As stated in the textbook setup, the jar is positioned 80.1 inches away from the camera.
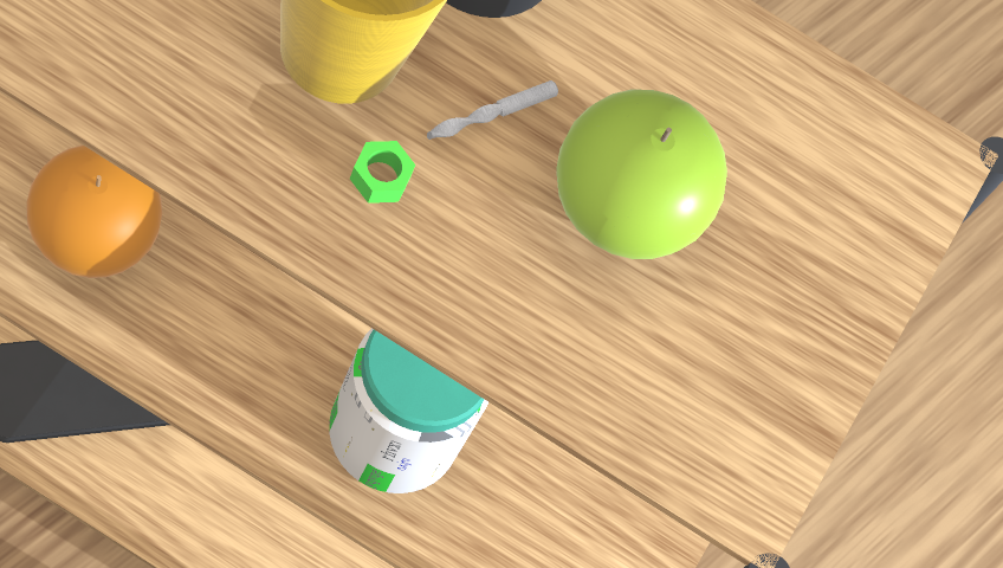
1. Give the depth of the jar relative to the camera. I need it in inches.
80.1 inches
